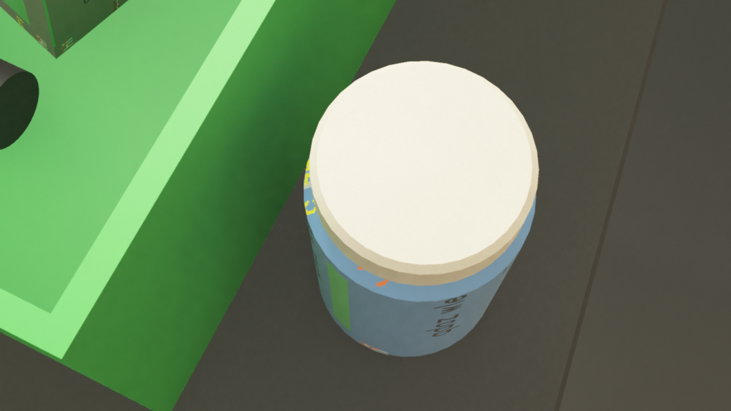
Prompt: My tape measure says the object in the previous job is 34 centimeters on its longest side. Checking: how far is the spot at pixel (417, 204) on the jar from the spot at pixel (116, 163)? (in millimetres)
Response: A string stretched from the spot at pixel (417, 204) on the jar to the spot at pixel (116, 163) would measure 159 millimeters.

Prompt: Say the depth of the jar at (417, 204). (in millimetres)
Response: The distance between the lens and the jar at (417, 204) is 231 millimeters.

